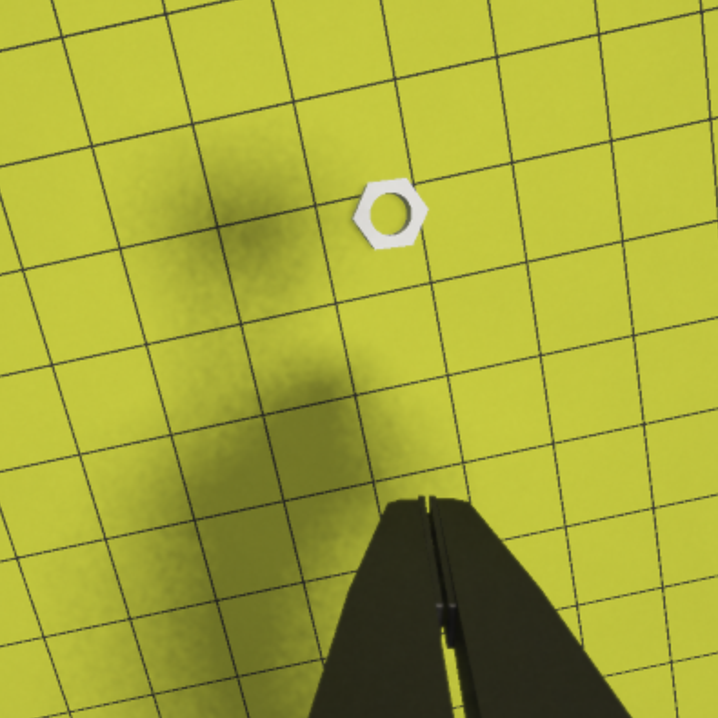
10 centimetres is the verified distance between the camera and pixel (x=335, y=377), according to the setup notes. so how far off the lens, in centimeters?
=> 10 centimetres
